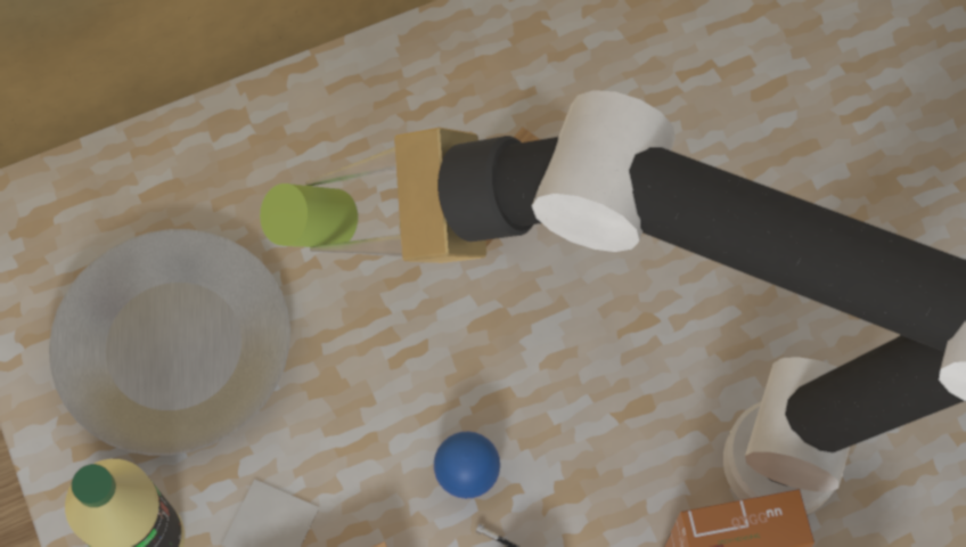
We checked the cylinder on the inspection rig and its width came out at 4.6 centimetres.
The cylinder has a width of 4.6 centimetres.
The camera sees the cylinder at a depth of 113.4 centimetres.
